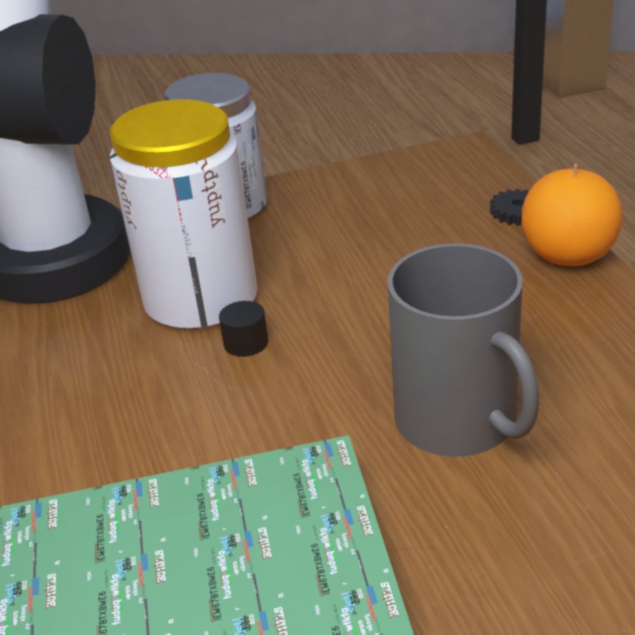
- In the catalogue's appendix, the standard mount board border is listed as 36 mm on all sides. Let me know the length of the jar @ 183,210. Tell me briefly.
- I'd put the jar @ 183,210 at 167 mm.
